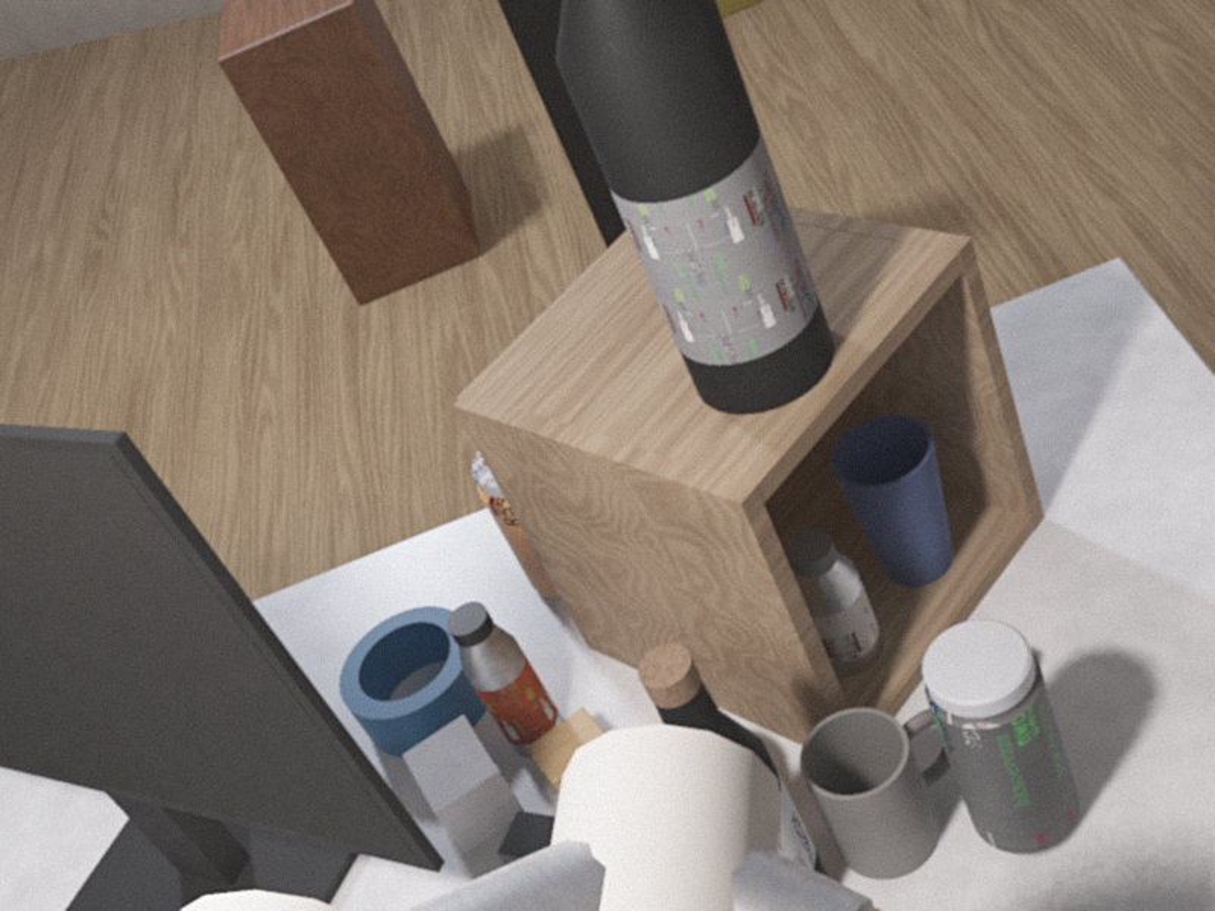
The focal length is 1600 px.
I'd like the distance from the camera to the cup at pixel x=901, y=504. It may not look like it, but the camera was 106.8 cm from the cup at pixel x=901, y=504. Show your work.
Distance = 106.8 cm, as given
So the depth is 106.8 cm.
